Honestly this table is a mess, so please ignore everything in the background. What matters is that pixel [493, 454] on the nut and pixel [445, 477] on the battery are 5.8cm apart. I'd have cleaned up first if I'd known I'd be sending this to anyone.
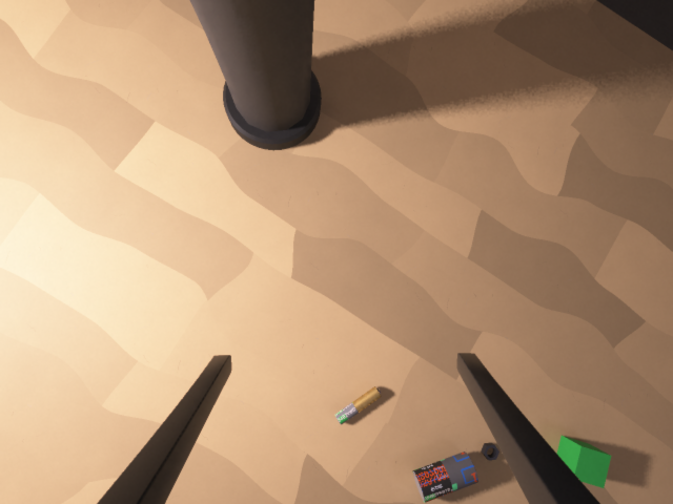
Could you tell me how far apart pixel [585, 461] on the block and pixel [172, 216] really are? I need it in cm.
42.4cm
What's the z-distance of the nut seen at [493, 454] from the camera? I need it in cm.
38.2cm
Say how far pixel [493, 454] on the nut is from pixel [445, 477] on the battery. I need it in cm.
5.8cm
